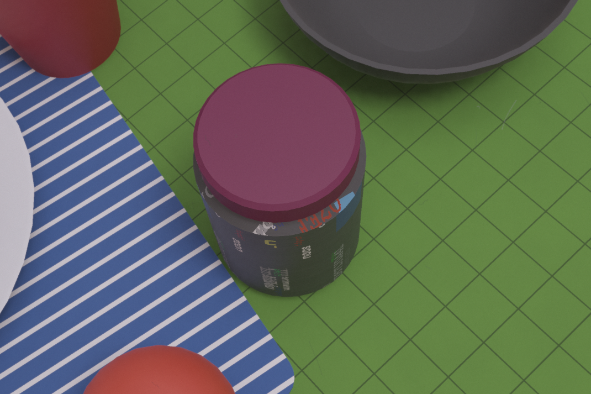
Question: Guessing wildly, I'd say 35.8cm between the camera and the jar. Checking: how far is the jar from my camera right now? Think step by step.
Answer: Physical size ≈ 6.7 cm
Edge pixels: (195, 179), (364, 179)
Apparent size = 364 - 195 = 169 px
Focal length ≈ 800 px
Depth = focal length * physical size / apparent size = 800 * 6.7 / 169 = 31.7 cm
